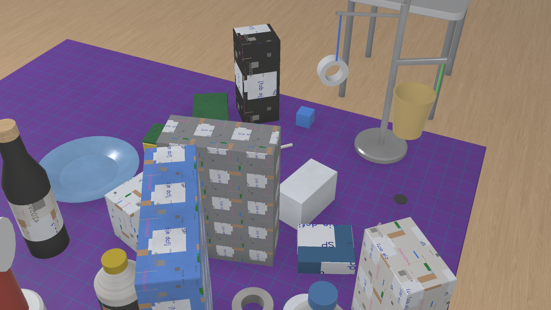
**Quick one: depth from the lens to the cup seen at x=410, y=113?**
around 86.2 centimetres

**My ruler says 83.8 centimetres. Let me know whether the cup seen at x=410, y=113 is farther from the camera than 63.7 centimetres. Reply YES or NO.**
YES

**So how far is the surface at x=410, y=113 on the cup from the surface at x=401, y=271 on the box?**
around 32.9 centimetres

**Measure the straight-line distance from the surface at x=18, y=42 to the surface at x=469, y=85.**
around 209.9 centimetres

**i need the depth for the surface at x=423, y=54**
around 250.9 centimetres

